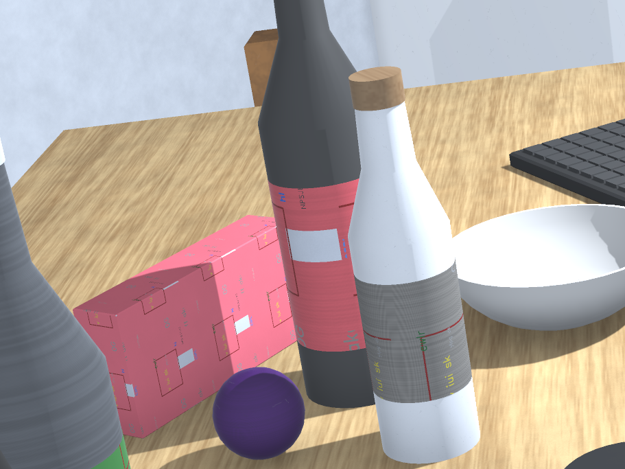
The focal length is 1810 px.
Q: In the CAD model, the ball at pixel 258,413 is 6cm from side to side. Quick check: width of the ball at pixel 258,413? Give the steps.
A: Physical size = 6.0 cm (as stated)
So the width is 6.0 cm.
